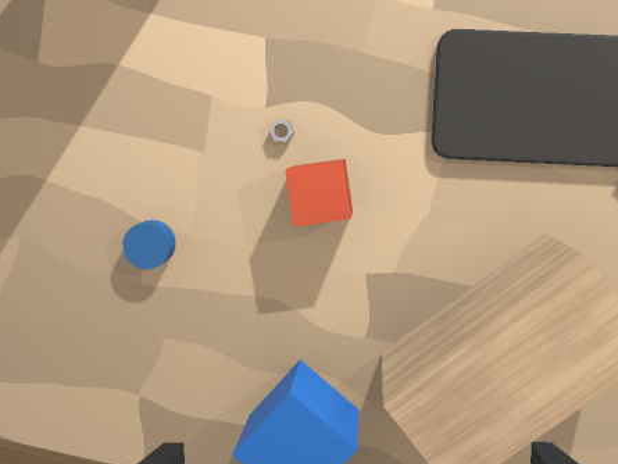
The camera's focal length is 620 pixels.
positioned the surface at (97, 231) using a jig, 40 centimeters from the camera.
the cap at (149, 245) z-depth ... 38.4 centimeters
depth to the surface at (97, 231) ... 40 centimeters
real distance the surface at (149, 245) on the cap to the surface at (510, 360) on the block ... 21.7 centimeters
